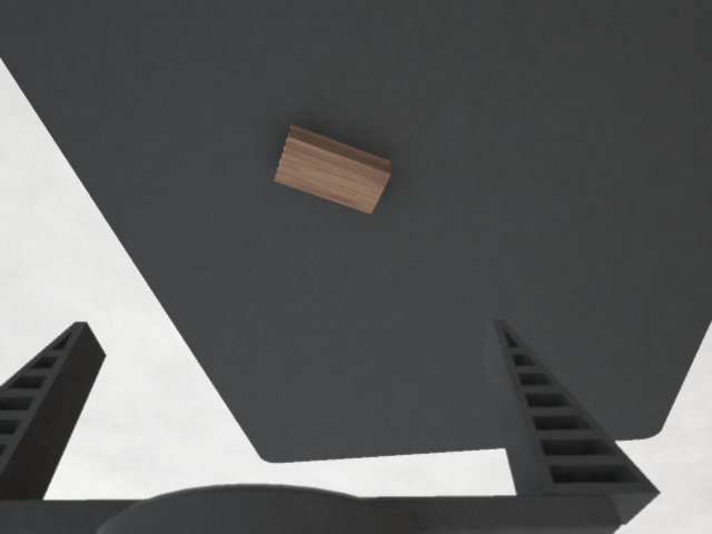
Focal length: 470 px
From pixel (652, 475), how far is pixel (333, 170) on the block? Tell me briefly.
44.1 cm
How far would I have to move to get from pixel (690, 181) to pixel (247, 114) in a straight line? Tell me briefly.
~22.3 cm
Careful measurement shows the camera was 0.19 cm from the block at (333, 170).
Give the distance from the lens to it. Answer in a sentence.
It looks closer to 22.5 cm, so I'd double-check that 0.19 cm.
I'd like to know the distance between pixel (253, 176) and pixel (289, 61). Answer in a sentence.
They're about 6.2 cm apart.
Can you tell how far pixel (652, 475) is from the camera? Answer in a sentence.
It's about 44.7 cm away.
